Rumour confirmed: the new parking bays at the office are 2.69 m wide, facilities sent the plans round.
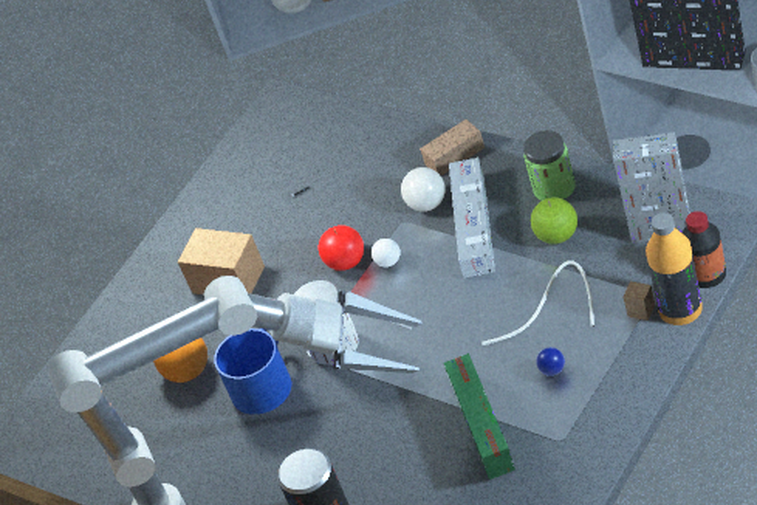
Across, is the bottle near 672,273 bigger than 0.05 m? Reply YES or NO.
YES

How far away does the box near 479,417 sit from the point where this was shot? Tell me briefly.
It's about 2.87 m away.

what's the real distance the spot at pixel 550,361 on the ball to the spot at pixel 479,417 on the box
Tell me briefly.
Looks like 0.14 m.

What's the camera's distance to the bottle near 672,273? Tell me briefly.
About 2.89 m.

